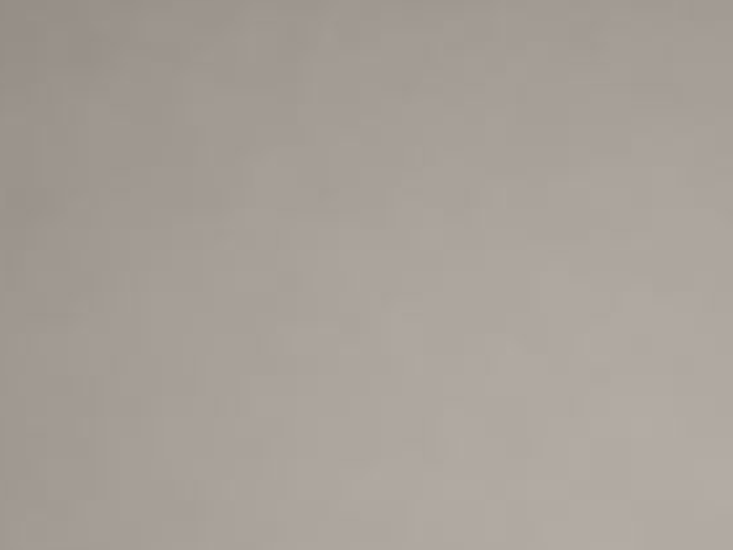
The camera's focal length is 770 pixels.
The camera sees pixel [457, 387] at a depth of 296 mm.
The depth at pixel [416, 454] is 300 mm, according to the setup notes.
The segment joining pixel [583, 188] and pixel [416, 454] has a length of 120 mm.
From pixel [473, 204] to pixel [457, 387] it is 69 mm.
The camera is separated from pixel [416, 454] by 300 mm.
